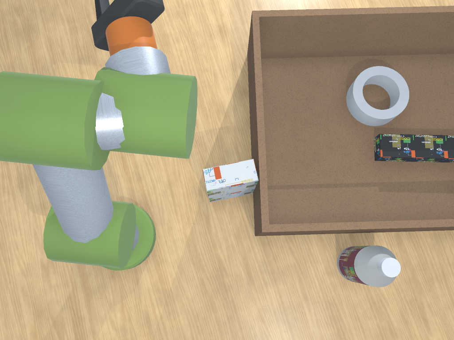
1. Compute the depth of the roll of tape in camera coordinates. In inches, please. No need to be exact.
34
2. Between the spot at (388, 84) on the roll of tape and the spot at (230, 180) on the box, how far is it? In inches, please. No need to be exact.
17
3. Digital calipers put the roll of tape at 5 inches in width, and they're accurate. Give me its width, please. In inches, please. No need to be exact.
5
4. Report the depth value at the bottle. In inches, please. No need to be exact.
27
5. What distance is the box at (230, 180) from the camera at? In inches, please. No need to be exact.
28
